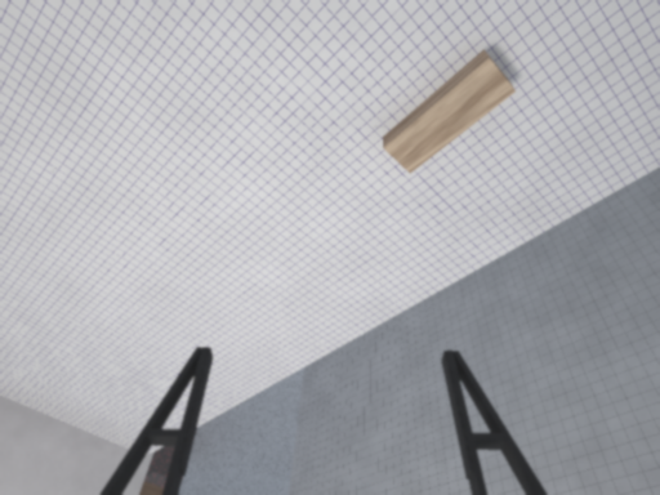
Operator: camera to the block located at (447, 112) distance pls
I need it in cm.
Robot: 34.8
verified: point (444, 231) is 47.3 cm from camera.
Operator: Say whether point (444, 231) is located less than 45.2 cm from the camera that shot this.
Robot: no
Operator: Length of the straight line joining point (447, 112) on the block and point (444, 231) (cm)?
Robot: 14
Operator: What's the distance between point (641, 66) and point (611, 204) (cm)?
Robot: 60.4
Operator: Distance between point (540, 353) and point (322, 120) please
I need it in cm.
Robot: 62.6
